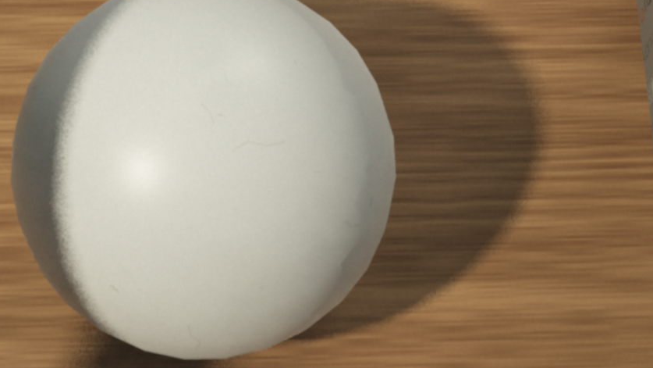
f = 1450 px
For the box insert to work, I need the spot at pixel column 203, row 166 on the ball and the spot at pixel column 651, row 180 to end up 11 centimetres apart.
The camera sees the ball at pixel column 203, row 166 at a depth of 21.9 centimetres.
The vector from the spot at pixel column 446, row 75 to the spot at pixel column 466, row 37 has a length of 1 centimetre.
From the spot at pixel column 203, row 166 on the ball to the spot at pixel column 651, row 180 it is 11.2 centimetres.
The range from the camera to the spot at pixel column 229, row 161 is 22 centimetres.
